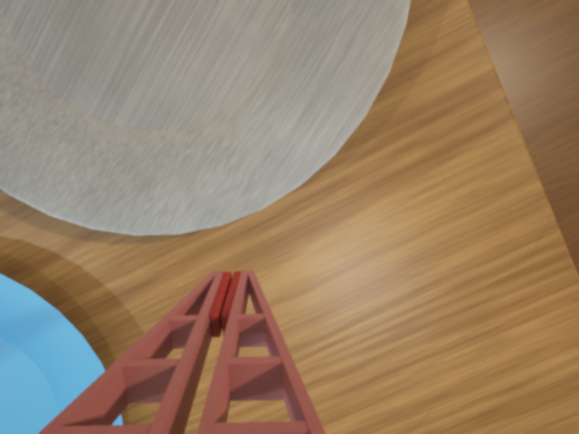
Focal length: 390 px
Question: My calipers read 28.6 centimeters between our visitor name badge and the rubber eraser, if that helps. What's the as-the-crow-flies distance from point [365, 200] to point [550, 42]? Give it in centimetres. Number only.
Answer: 101.8

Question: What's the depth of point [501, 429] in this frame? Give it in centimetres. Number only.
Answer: 22.6

